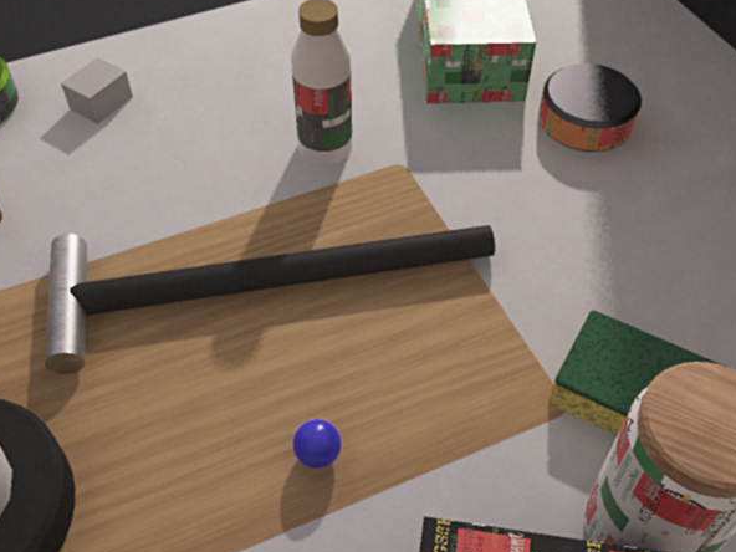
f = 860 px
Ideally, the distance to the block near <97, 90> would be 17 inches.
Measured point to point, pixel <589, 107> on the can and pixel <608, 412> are 11.5 inches apart.
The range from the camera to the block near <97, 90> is 29.8 inches.
